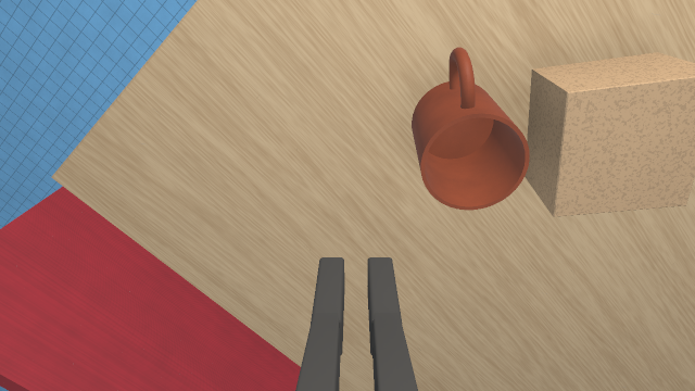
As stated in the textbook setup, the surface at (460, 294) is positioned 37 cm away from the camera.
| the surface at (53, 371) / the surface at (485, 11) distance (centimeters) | 45 |
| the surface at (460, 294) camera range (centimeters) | 37 |
